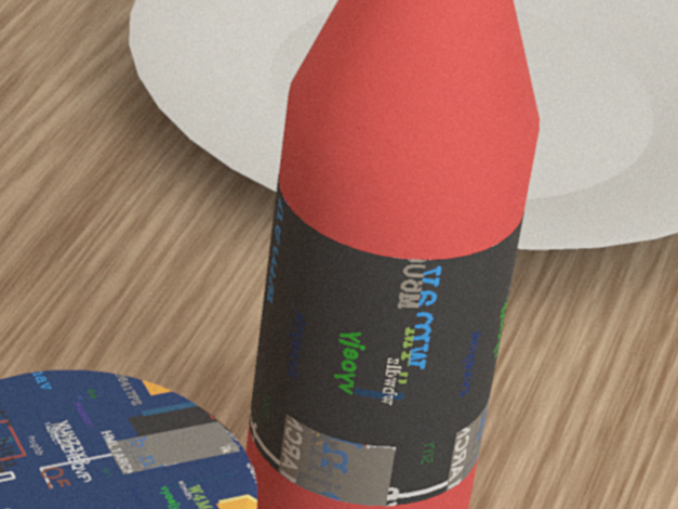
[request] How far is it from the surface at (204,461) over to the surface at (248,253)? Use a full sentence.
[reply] A string stretched from the surface at (204,461) to the surface at (248,253) would measure 0.27 meters.
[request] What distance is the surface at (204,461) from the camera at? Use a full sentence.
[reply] The camera sees the surface at (204,461) at a depth of 0.512 meters.
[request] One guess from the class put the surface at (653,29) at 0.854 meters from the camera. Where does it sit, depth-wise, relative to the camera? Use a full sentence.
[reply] The range from the camera to the surface at (653,29) is 0.905 meters.
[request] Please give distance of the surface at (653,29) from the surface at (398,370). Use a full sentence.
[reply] Going straight from the surface at (653,29) to the surface at (398,370) covers 0.338 meters.
